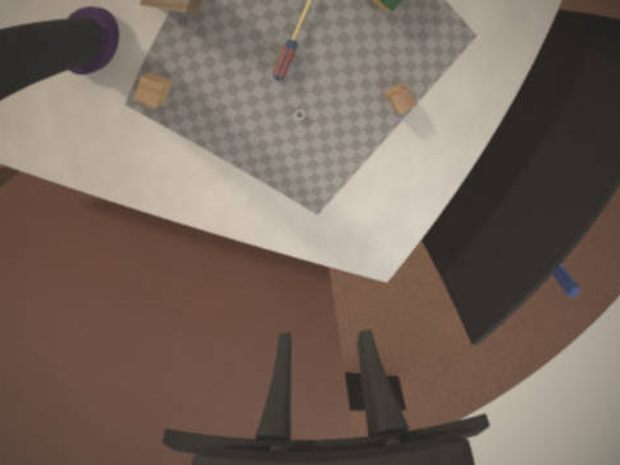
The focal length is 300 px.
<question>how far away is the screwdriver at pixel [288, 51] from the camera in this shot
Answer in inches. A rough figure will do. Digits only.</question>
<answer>11</answer>
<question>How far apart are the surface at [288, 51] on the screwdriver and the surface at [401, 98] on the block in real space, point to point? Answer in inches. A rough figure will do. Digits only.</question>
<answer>5</answer>
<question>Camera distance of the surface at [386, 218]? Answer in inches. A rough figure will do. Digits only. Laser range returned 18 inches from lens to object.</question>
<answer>18</answer>
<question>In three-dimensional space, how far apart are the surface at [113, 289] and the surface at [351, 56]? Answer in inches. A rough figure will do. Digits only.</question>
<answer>23</answer>
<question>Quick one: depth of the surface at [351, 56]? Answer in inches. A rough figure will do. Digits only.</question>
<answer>12</answer>
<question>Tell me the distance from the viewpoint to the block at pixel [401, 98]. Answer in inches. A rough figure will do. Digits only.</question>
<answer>13</answer>
